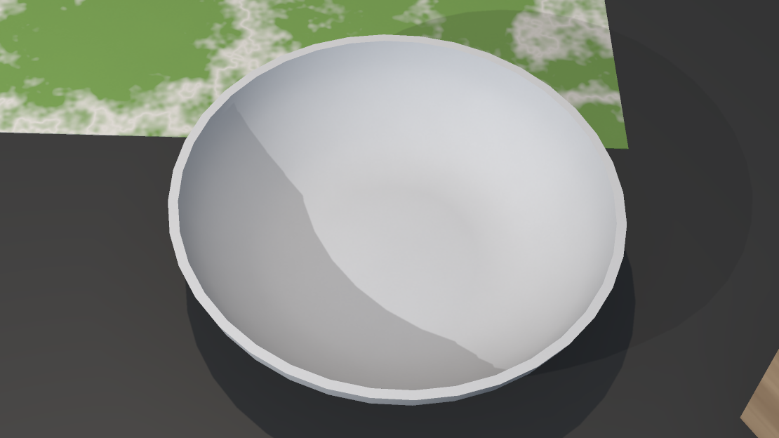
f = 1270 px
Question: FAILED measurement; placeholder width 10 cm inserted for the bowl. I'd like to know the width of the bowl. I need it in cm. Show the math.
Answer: Distance ≈ 37.9 cm
Opposite edges: (169, 208), (625, 231)
Apparent span = √((625 − 169)² + (231 − 208)²) = 457 px
True span = distance × apparent span / focal length = 37.9 × 457 / 1270 = 13.6 cm
